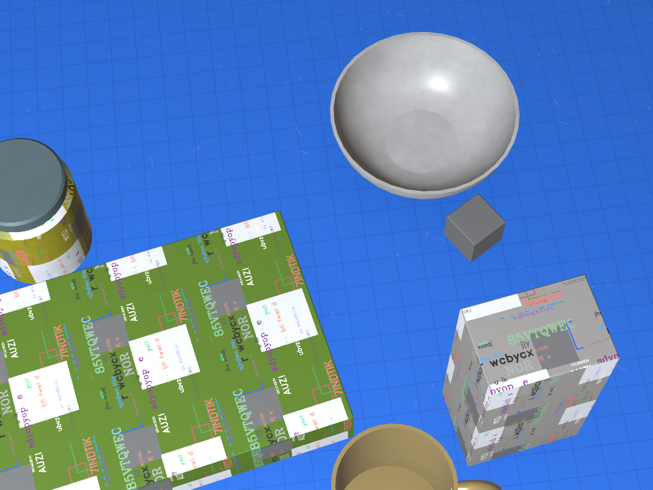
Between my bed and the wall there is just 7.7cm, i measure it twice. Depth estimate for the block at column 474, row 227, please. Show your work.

Physical span ~ 4.6 cm
Edges: (454, 245), (493, 209)
Apparent span = sqrt((493 - 454)**2 + (245 - 209)**2) = 53 px
Focal length ~ 1290 px
Distance from the camera = focal length * physical span / apparent span = 1290 * 4.6 / 53 = 112.0 cm
